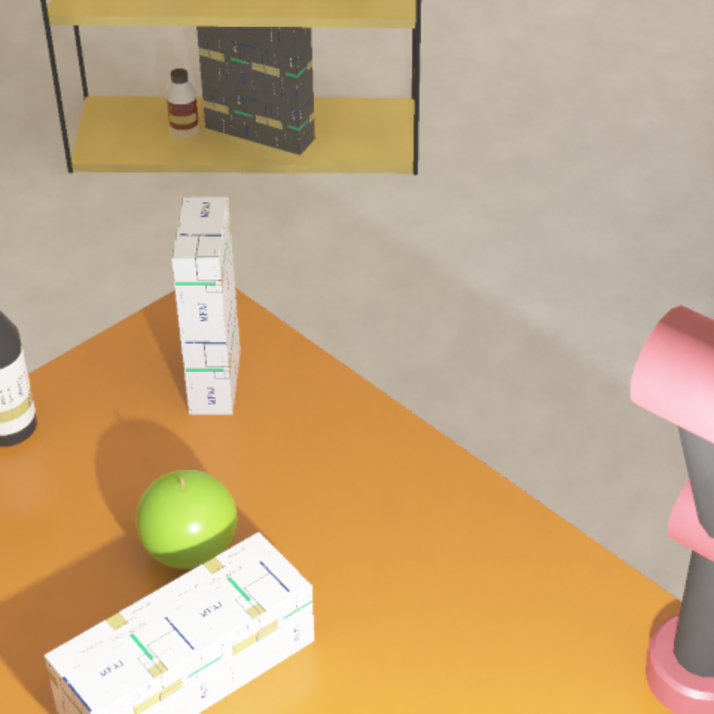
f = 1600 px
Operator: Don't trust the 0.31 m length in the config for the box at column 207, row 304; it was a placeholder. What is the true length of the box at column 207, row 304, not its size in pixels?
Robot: 0.2 m
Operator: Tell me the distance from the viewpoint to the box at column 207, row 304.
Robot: 1.37 m
